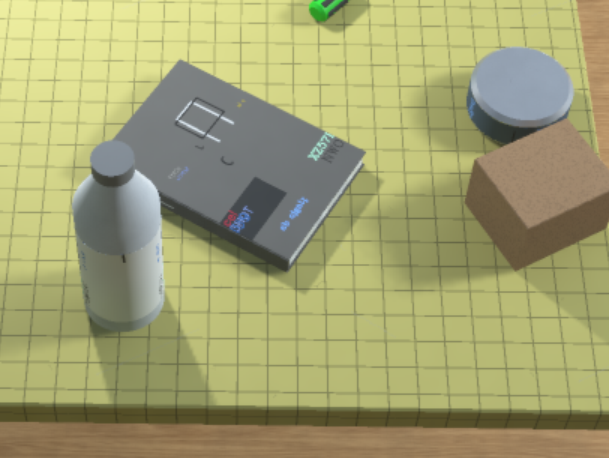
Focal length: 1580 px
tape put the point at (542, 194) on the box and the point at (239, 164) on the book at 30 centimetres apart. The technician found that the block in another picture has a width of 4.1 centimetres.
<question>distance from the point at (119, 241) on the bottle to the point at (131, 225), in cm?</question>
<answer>1.7</answer>
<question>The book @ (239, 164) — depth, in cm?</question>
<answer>157.8</answer>
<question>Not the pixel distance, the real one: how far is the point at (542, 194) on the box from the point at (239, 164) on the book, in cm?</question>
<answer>30</answer>
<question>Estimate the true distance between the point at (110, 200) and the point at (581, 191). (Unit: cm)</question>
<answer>46.2</answer>
